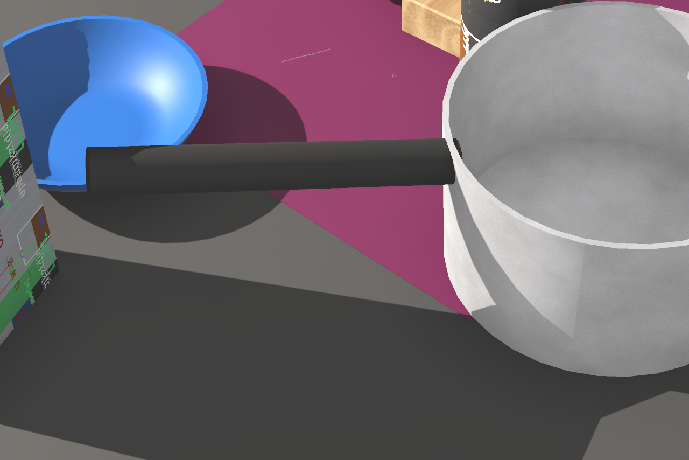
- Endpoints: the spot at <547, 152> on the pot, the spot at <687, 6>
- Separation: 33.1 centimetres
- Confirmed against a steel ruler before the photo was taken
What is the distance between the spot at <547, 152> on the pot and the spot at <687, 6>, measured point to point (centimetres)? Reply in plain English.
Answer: That's given as 33.1 centimetres.
